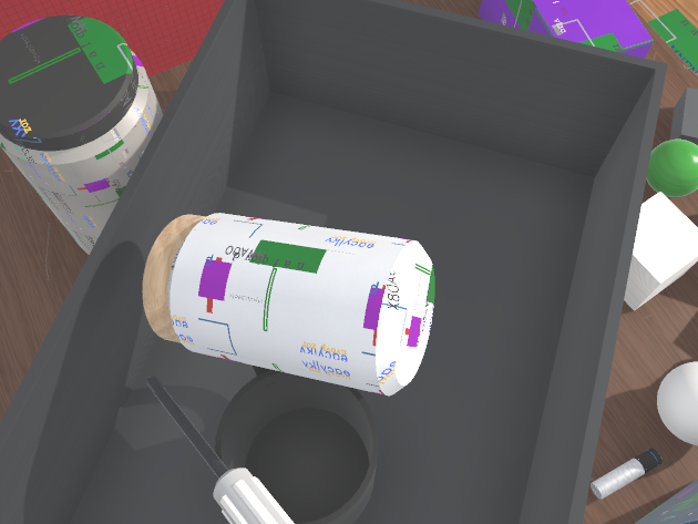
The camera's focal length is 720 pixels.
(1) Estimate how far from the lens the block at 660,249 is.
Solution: ~44.5 cm
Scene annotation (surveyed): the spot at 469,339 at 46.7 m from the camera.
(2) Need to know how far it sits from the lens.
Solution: That 46.7 m doesn't fit this picture. I'd estimate 46.7 cm.
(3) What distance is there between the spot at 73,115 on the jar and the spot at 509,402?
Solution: ~30 cm
